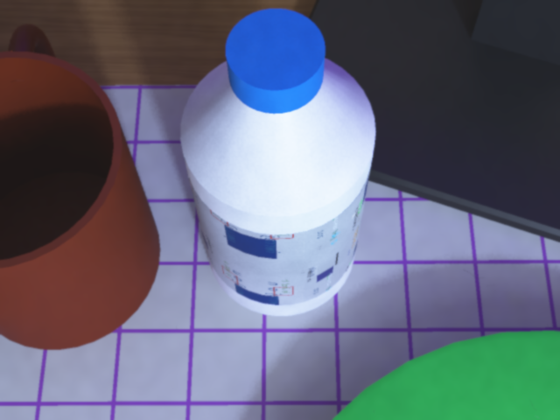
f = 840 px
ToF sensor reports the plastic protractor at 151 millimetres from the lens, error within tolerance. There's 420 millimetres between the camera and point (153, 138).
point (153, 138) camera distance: 420 millimetres
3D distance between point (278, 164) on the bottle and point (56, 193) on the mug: 168 millimetres
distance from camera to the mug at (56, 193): 403 millimetres
